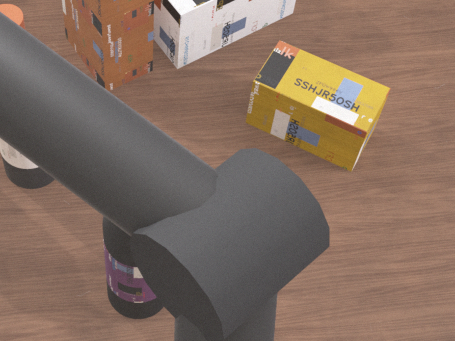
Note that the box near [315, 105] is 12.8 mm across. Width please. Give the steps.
12.8 mm can't be right, so I'll go by the picture.
Distance from the camera ≈ 87.7 cm
Edges: (255, 77), (372, 130)
Size in the image = √((372 - 255)² + (130 - 77)²) = 128 px
Focal length ≈ 880 px
Real size = distance from the camera · size in the image / focal length = 87.7 · 128 / 880 = 12.8 cm
